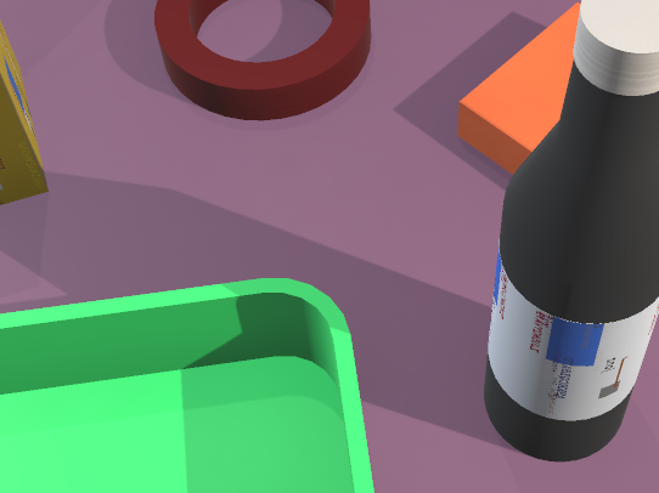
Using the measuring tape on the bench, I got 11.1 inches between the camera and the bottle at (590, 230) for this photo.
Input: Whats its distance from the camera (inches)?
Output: 11.1 inches
